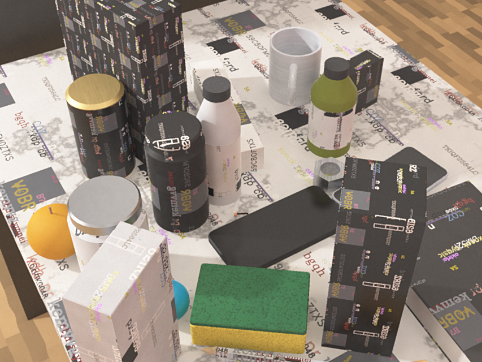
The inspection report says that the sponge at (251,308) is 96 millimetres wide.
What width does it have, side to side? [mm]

96 millimetres

